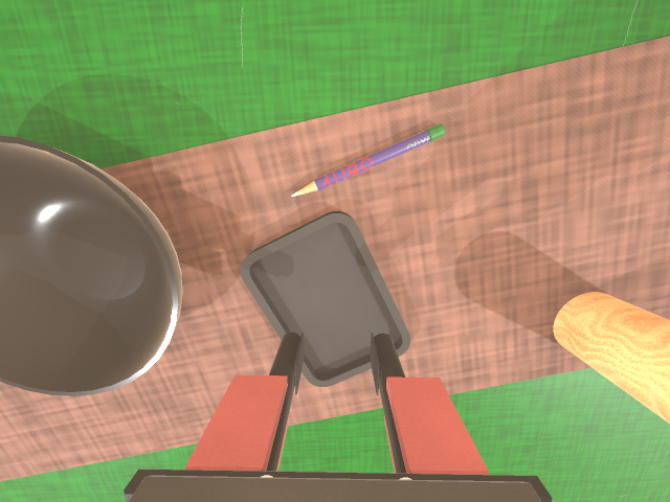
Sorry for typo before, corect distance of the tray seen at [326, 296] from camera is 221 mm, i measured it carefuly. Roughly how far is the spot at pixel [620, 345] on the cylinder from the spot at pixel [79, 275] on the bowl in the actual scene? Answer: 408 mm
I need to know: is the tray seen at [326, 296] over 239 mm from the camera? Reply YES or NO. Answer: NO
